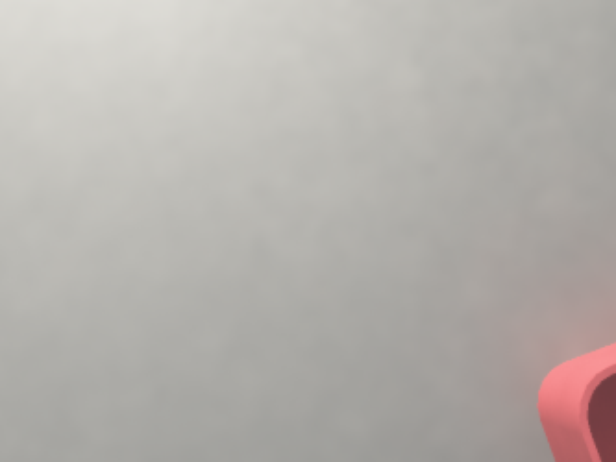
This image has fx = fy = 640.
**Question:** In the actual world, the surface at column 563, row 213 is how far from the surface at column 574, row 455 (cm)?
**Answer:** around 9.3 centimetres

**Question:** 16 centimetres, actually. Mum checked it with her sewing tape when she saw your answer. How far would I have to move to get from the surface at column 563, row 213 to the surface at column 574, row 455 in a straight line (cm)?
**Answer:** 16 centimetres

